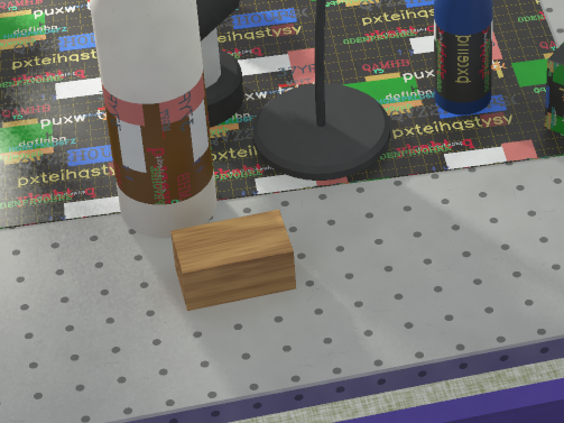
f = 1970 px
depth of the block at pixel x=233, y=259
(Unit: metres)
1.67 m.
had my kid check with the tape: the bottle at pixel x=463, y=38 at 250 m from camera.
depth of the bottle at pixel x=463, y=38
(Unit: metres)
It looks closer to 1.79 m, so I'd double-check that 250 m.
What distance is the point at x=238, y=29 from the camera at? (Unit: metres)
1.97 m.
